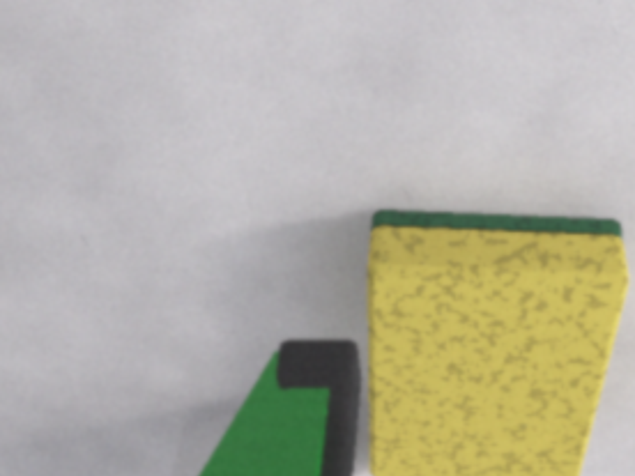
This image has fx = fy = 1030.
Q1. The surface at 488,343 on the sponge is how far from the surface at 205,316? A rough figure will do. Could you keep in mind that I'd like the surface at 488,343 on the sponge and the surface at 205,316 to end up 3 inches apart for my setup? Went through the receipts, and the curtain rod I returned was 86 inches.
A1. 4 inches

